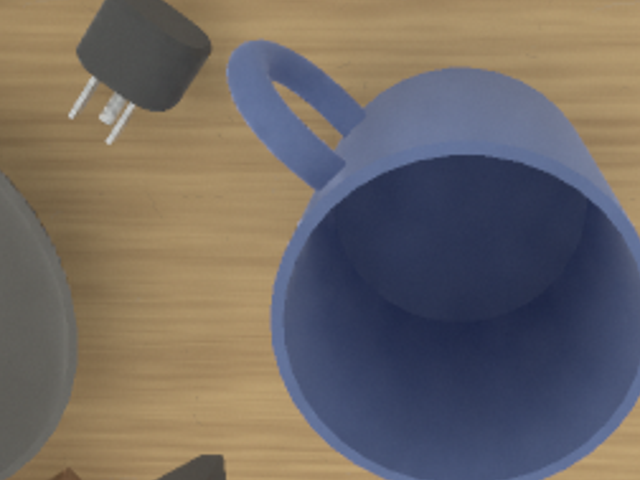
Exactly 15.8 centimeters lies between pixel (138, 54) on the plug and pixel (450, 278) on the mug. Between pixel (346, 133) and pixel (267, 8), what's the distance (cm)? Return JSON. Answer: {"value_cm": 6.6}
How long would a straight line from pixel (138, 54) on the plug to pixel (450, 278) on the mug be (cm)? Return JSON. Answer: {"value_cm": 15.8}
